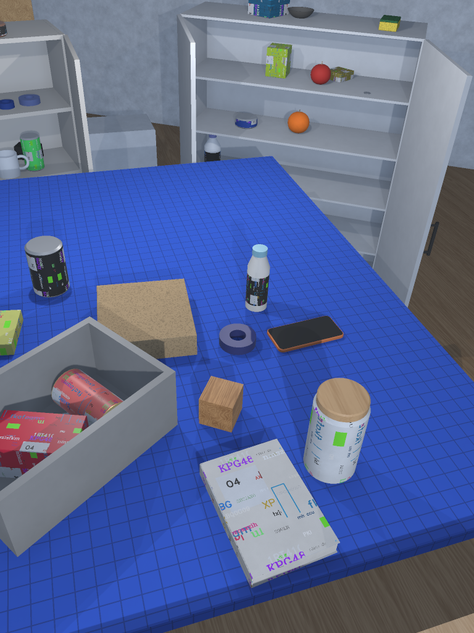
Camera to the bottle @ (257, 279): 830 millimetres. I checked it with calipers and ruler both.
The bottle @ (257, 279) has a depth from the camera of 830 millimetres.
